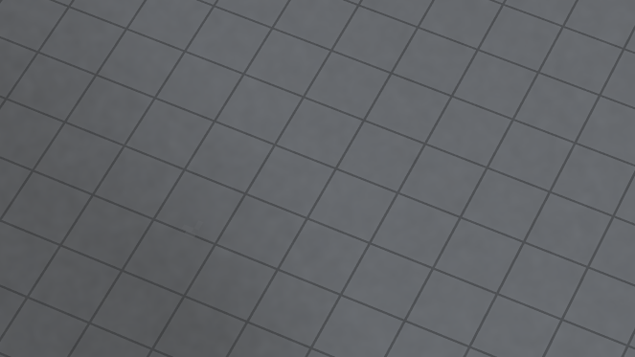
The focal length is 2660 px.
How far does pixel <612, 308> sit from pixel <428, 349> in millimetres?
Around 27 mm, point to point.
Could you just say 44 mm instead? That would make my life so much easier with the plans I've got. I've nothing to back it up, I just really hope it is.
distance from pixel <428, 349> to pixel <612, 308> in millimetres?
About 27 mm.
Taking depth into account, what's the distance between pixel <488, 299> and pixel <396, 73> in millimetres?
42 mm
